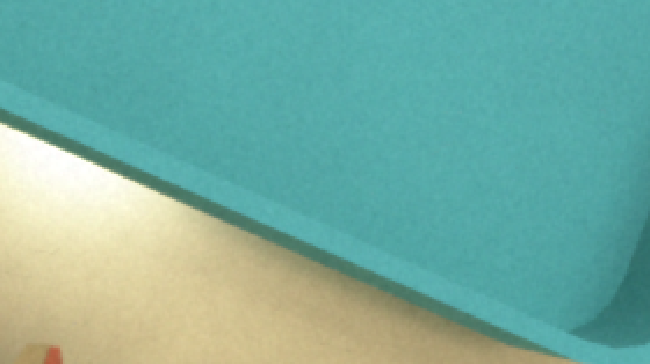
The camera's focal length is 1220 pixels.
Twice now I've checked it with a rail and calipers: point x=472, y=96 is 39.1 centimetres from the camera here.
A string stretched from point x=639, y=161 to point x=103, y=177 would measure 17.7 centimetres.
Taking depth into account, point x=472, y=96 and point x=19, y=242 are 14.8 centimetres apart.
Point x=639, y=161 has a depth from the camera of 40.7 centimetres.
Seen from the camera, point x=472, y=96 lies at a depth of 39.1 centimetres.
